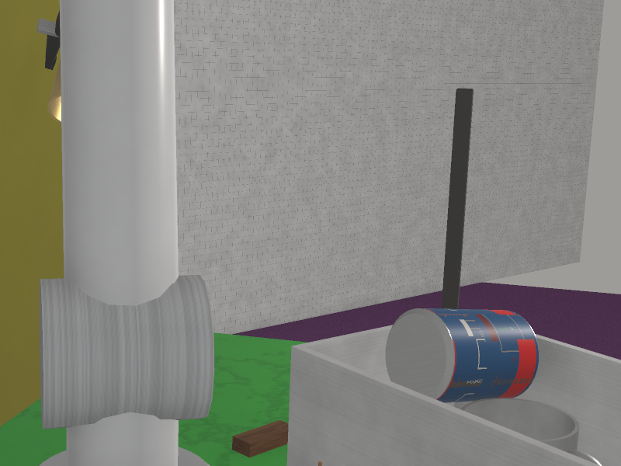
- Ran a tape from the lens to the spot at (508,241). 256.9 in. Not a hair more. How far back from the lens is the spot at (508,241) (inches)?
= 256.9
